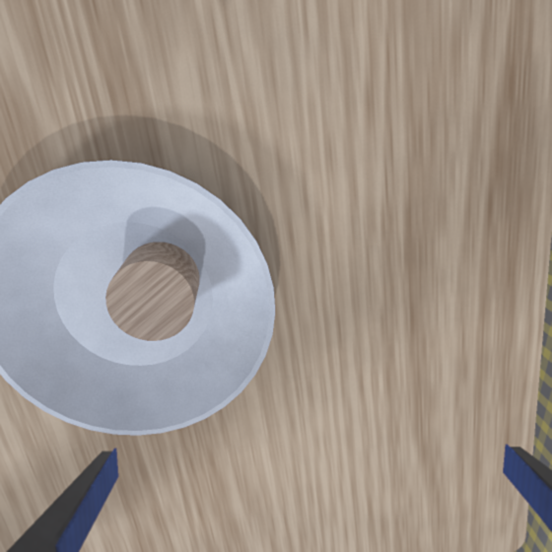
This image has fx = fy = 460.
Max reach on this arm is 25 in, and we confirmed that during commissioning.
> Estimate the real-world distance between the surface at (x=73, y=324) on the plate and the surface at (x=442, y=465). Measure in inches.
10.1 in.
